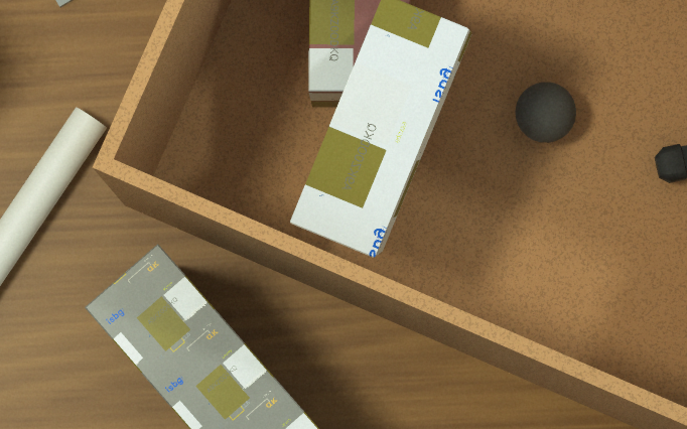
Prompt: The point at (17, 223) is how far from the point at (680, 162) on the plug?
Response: 0.44 m

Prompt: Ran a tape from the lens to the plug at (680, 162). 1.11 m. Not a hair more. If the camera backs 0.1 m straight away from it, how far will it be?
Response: 1.21 m

